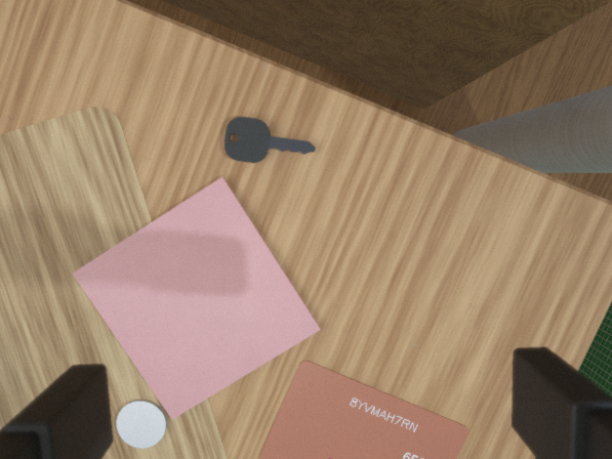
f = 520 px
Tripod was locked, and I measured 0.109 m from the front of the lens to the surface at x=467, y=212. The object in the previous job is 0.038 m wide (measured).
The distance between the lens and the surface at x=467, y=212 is 0.109 m.
